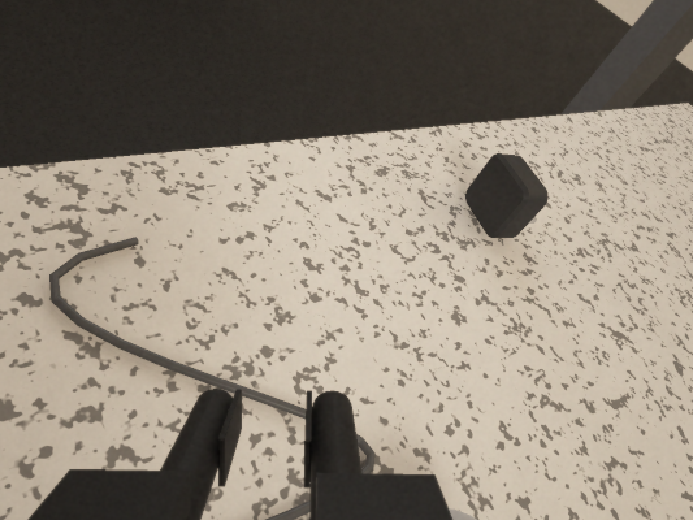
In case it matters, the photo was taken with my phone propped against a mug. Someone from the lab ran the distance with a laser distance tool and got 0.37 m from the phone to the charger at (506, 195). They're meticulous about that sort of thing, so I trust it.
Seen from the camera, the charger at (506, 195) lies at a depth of 0.37 m.
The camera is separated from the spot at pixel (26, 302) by 0.221 m.
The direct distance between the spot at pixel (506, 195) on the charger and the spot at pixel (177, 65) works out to 1.468 m.
